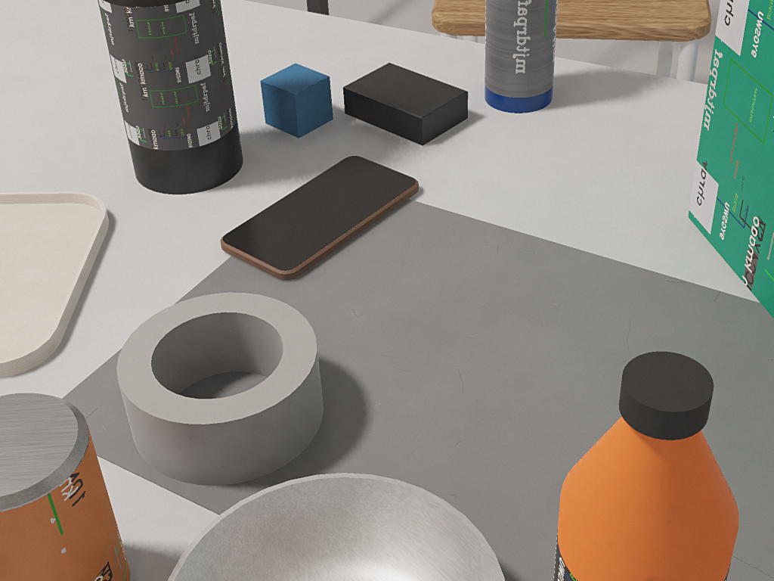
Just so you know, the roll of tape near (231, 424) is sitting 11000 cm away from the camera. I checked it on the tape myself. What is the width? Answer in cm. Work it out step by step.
11000 cm can't be right, so I'll go by the picture.
Distance ≈ 61.3 cm
Opposite edges: (123, 399), (319, 378)
Span in the image = √((319 - 123)² + (399 - 378)²) = 197 px
Focal length ≈ 1090 px
Physical span = distance × span in the image / focal length = 61.3 × 197 / 1090 = 11.1 cm
